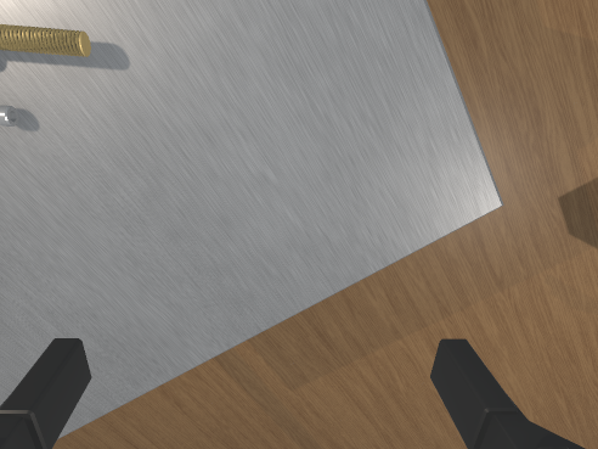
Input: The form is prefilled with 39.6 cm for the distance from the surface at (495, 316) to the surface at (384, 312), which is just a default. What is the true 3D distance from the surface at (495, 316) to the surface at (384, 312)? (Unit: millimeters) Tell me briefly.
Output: Going straight from the surface at (495, 316) to the surface at (384, 312) covers 402 millimeters.
